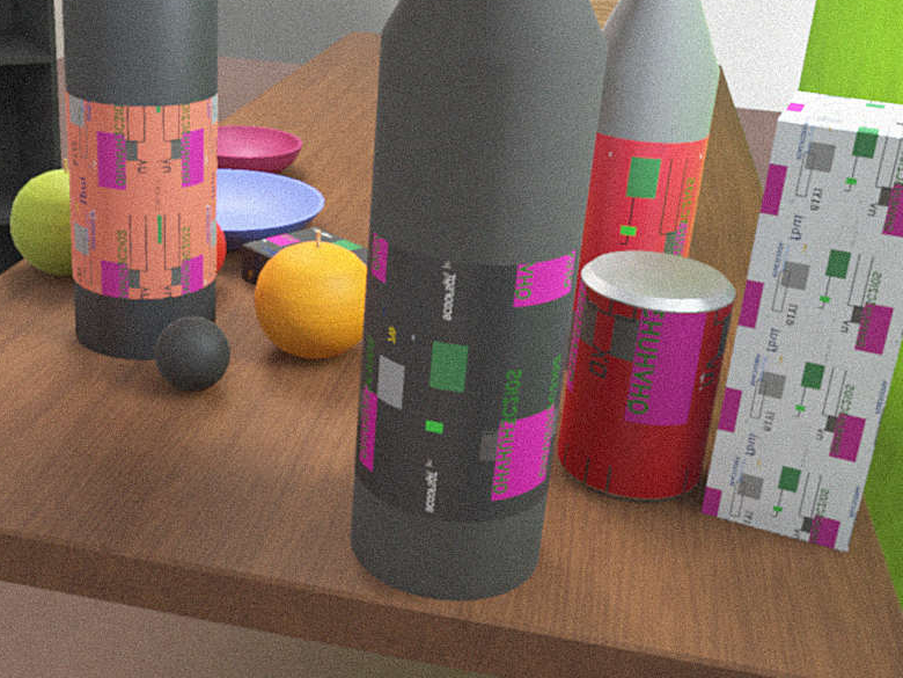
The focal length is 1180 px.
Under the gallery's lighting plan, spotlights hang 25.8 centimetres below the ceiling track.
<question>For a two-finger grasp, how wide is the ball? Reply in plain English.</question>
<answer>Edge to edge, the ball spans 4.1 centimetres.</answer>
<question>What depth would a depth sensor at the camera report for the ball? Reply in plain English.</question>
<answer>Along the camera's viewing axis, the ball is 65.3 centimetres out.</answer>
